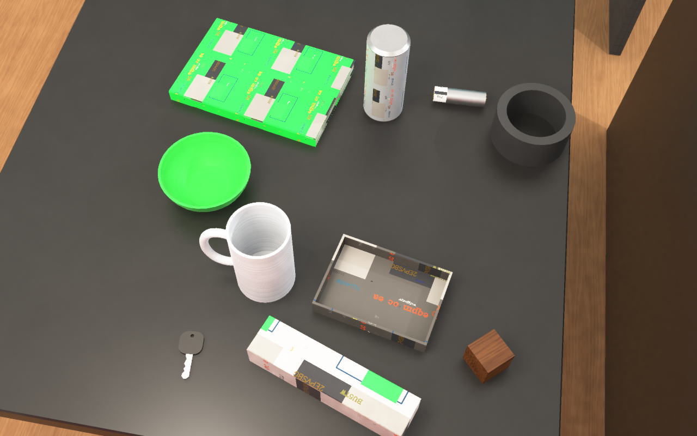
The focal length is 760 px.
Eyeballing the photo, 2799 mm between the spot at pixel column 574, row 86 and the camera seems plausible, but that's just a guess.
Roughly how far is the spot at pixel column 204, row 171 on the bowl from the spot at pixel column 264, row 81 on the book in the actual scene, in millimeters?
157 mm

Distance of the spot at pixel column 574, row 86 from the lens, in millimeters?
2010 mm

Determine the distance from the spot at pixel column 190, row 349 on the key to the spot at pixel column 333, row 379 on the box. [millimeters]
170 mm

